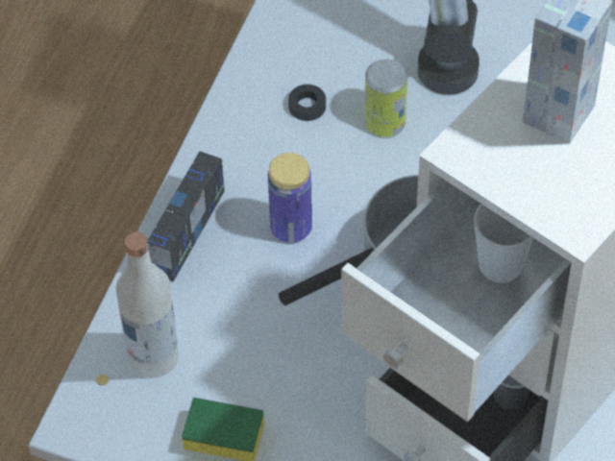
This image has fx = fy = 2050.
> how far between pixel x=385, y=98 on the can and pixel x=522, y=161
62 cm
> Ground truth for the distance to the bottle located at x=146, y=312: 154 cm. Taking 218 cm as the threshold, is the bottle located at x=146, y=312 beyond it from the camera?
No
